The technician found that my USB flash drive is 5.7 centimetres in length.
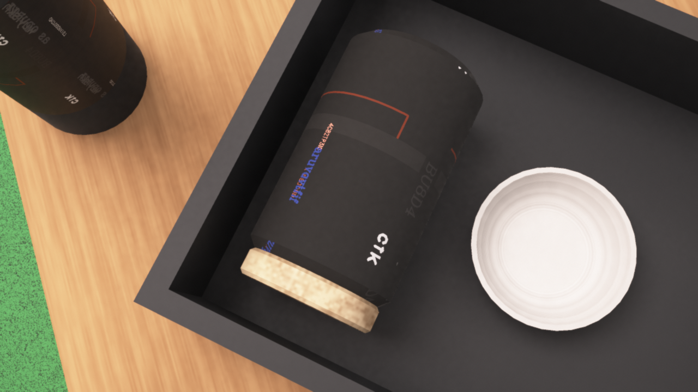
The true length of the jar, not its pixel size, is 15 centimetres.
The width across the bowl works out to 9 centimetres.
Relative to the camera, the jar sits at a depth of 33 centimetres.
